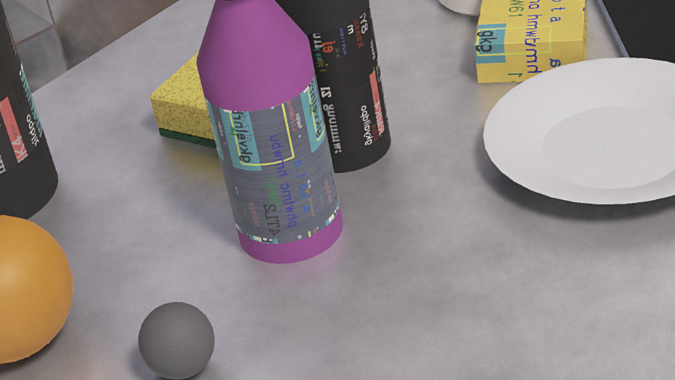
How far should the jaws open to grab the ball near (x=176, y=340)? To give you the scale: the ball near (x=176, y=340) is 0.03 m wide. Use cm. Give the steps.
True size ≈ 3.0 cm (as stated)
There's nothing to calculate: the width is 3.0 cm.
